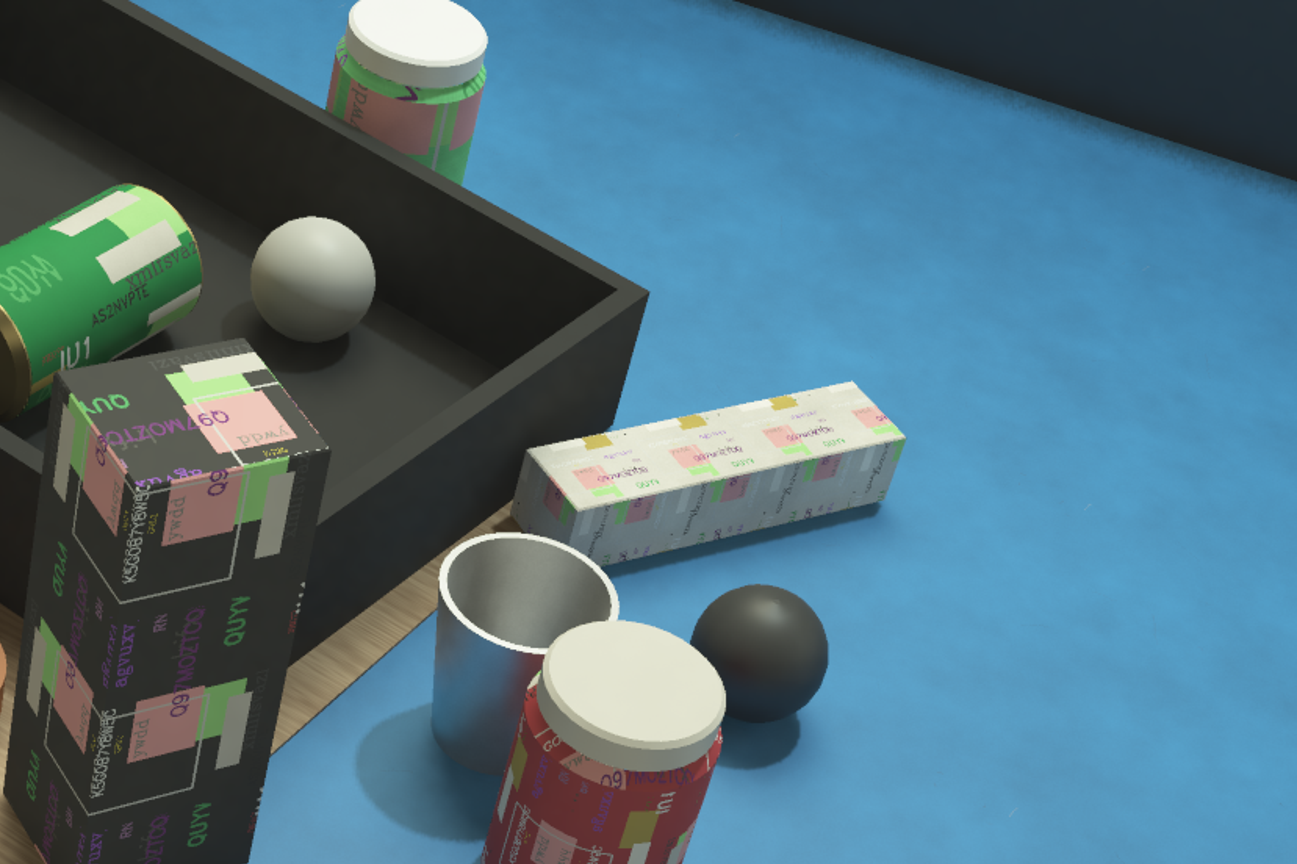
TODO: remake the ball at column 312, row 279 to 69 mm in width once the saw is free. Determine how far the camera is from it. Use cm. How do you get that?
Real size: about 5.5 cm
Edge pixels: (251, 280), (374, 280)
Apparent size = 374 - 251 = 123 px
Focal length: about 2960 px
Distance = focal length * real size / apparent size = 2960 * 5.5 / 123 = 132.4 cm
